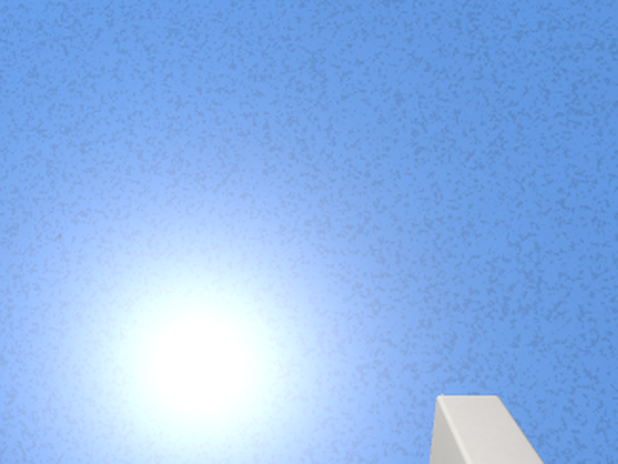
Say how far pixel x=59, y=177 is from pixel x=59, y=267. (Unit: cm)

2.3 centimetres

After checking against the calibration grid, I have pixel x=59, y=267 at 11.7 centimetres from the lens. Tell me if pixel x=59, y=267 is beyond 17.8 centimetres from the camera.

no

